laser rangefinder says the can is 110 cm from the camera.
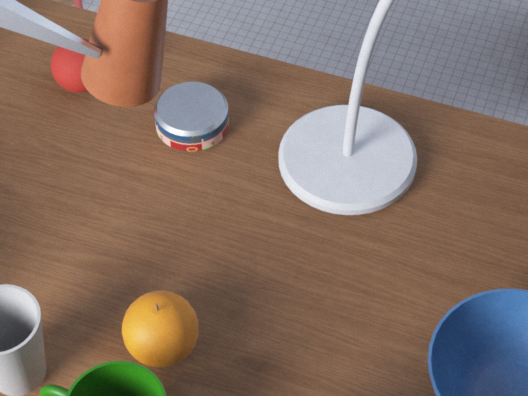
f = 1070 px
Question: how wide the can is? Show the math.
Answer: Depth = 110.0 cm (your figure)
Edge pixels: (155, 118), (228, 114)
Size in the image = √((228 - 155)² + (118 - 114)²) = 73 px
Actual size = depth · size in the image / focal length = 110.0 · 73 / 1070 = 7.5 cm
